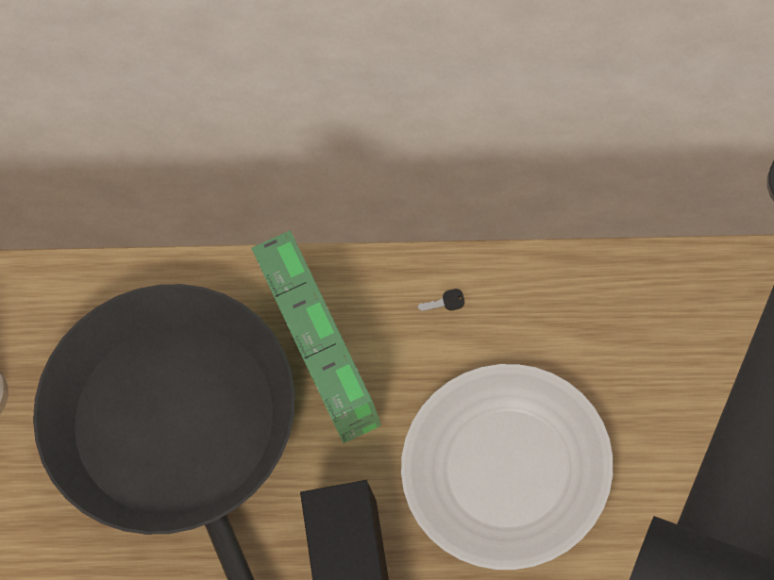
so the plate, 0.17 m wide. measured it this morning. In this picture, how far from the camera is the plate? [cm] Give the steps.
True span = 17.0 cm (as stated)
Opposite edges: (401, 466), (612, 466)
Span in the image = 612 - 401 = 211 px
Focal length ≈ 1680 px
Distance = focal length * true span / span in the image = 1680 * 17.0 / 211 = 135.4 cm
